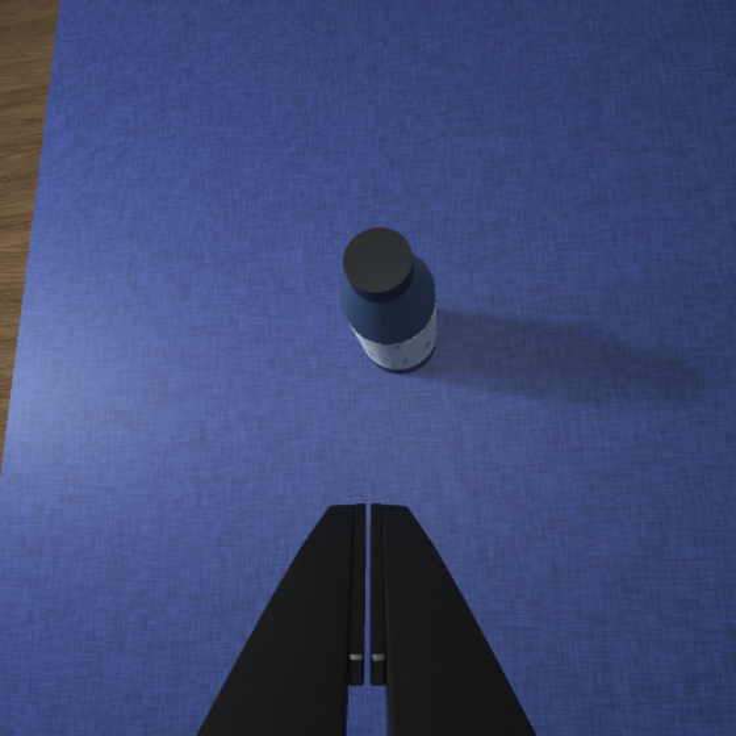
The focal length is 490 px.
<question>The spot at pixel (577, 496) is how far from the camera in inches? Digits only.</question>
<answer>11.4</answer>
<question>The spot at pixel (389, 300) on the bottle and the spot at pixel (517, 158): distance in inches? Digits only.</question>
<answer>7.8</answer>
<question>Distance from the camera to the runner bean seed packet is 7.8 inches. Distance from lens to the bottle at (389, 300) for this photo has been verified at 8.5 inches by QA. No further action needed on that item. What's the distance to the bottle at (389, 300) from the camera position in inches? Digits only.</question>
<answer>8.5</answer>
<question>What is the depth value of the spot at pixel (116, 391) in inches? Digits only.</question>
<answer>13.8</answer>
